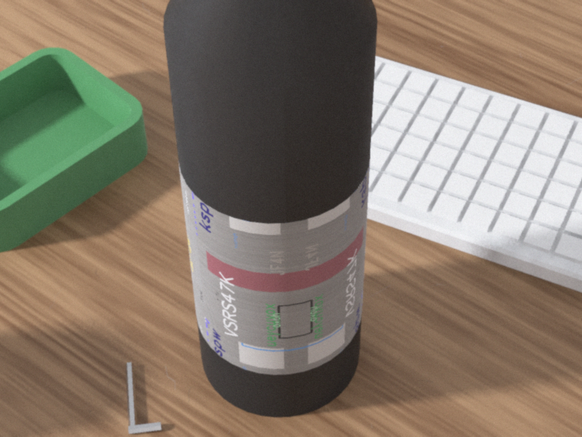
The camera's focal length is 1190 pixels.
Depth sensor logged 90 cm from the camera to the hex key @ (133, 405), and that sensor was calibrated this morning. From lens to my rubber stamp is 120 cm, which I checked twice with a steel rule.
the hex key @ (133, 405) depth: 90 cm
